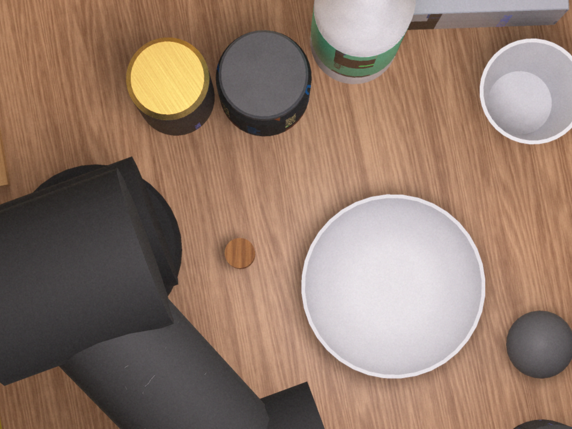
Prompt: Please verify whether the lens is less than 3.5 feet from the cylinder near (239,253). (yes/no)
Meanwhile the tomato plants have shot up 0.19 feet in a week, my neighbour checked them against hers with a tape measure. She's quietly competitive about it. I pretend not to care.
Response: No

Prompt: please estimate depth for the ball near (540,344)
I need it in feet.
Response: 4.5 feet

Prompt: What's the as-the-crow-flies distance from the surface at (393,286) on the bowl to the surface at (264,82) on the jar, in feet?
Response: 0.7 feet

